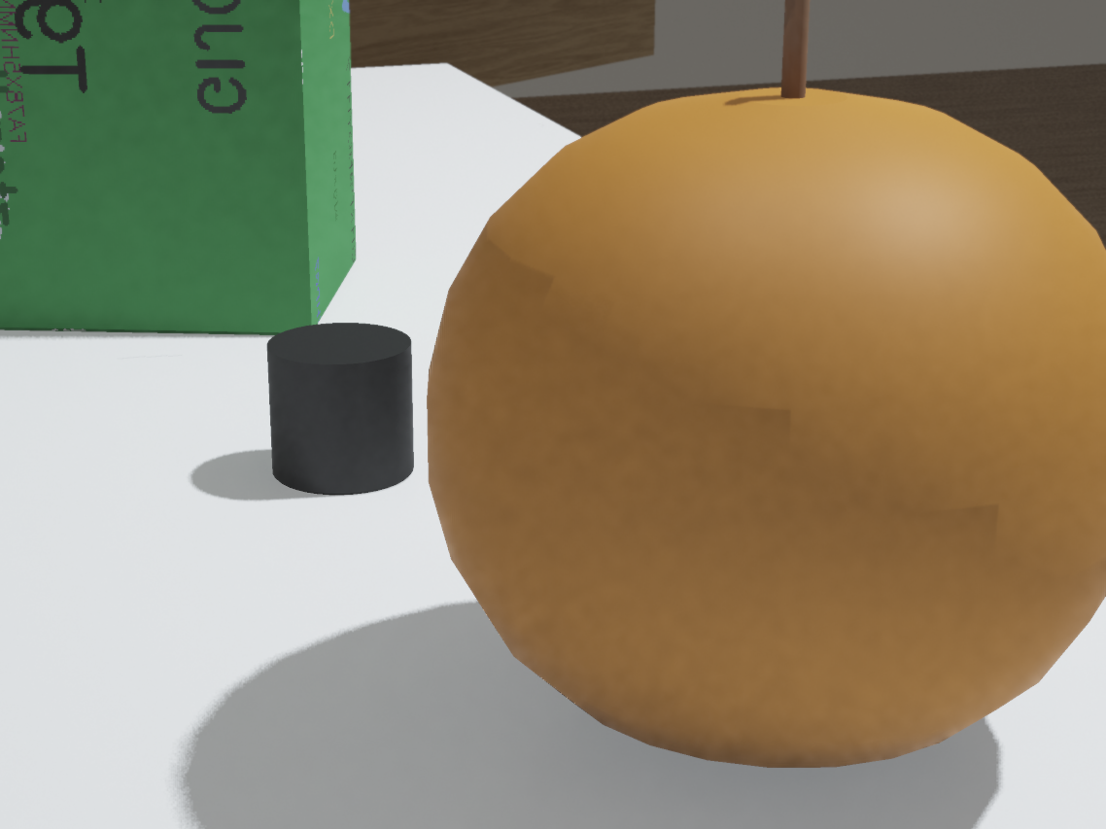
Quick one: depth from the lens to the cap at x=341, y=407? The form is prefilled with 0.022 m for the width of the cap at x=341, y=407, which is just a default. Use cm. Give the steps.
Real size ≈ 2.1 cm
Opposite edges: (270, 410), (412, 407)
Size in the image = √((412 − 270)² + (410 − 407)²) = 142 px
Focal length ≈ 1930 px
Depth = focal length × real size ÷ size in the image = 1930 × 2.1 ÷ 142 = 28.5 cm
